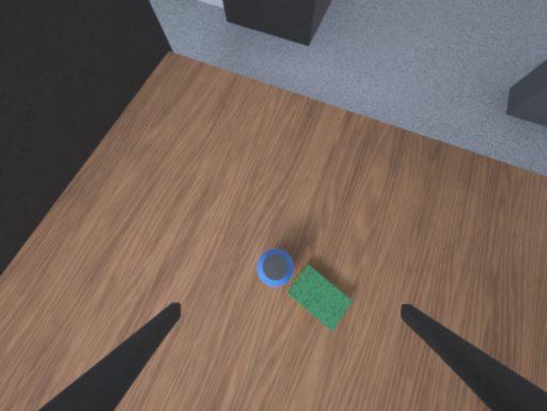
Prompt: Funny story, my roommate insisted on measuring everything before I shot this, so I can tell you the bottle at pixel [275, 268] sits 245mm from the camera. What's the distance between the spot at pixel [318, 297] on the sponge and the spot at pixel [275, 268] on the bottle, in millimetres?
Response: 128mm

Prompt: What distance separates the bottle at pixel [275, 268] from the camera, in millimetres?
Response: 245mm

